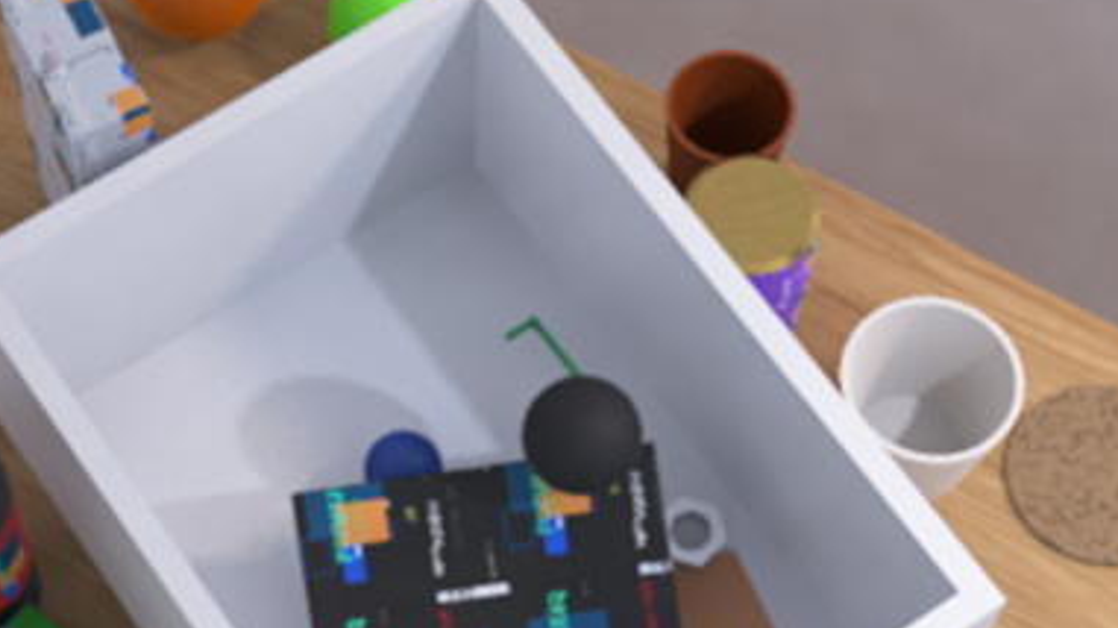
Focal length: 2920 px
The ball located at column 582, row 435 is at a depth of 4.4 feet.
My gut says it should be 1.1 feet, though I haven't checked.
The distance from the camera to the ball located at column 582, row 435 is 4.4 feet.
